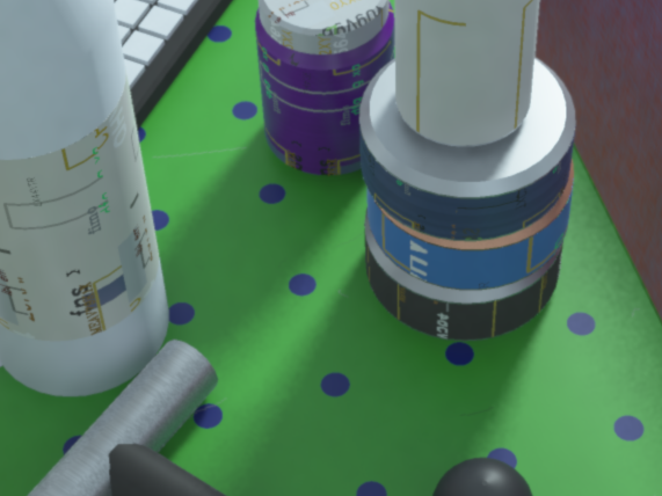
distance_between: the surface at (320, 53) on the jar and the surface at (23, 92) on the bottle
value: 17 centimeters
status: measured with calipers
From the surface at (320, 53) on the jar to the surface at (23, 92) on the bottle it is 17 centimeters.
